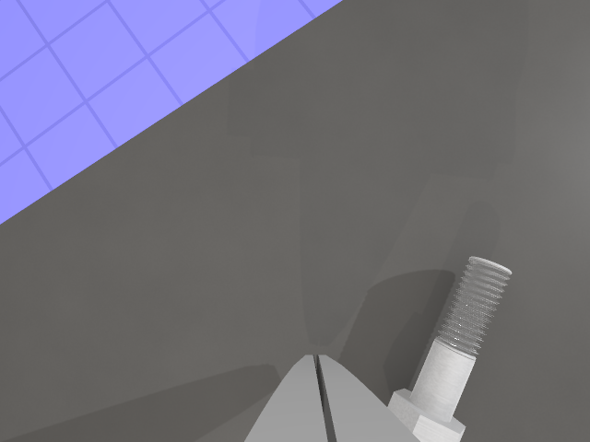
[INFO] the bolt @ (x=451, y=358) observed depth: 132 mm.
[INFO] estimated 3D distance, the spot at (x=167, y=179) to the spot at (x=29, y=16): 112 mm.
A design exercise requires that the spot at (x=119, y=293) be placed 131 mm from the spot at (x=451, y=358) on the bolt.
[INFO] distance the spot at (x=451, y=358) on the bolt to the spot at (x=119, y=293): 142 mm.
